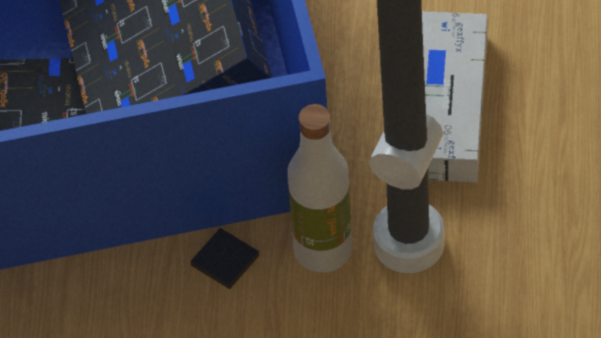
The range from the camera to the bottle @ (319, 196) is 3.69 meters.
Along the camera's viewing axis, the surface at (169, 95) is 3.8 meters out.
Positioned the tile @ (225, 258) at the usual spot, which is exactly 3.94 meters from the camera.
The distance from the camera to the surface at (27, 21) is 4.13 meters.
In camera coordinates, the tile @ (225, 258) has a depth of 3.94 meters.
